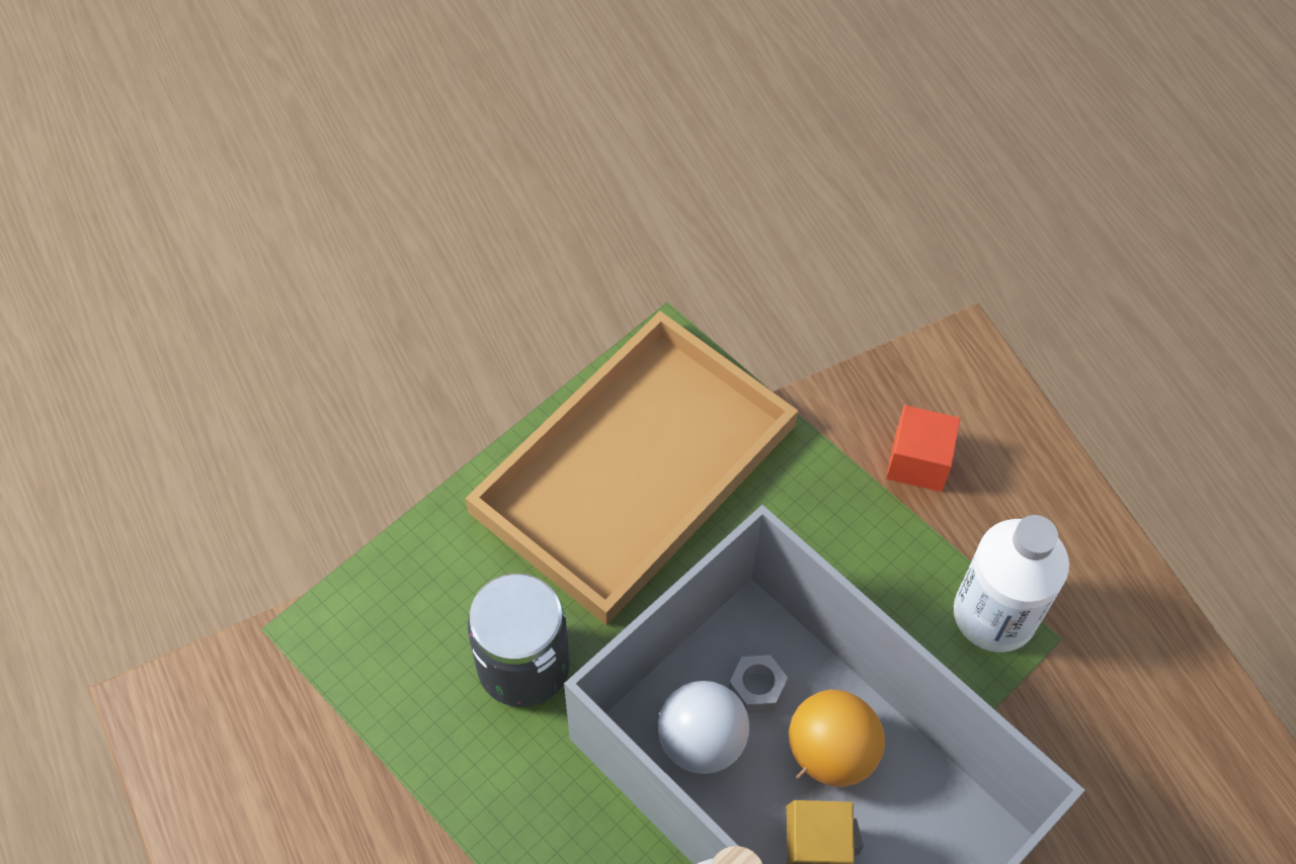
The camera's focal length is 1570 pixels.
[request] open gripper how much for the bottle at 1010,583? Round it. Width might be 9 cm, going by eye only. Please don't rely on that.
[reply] 7 cm.
